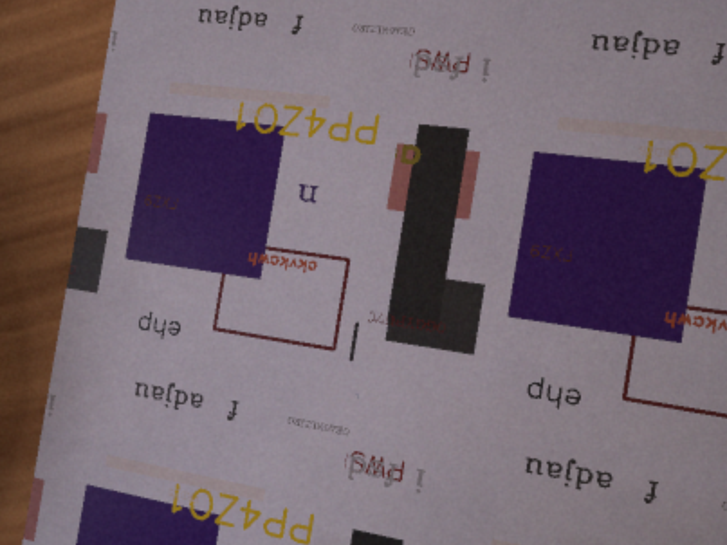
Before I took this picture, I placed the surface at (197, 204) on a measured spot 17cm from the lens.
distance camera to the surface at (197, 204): 17cm
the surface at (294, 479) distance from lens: 15.4cm
